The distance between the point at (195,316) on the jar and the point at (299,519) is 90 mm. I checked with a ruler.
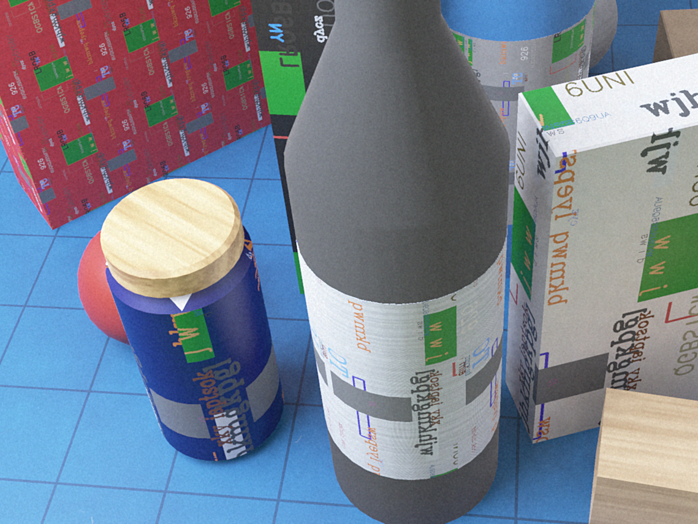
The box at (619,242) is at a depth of 318 mm.
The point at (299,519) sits 373 mm from the camera.
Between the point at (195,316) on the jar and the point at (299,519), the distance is 90 mm.
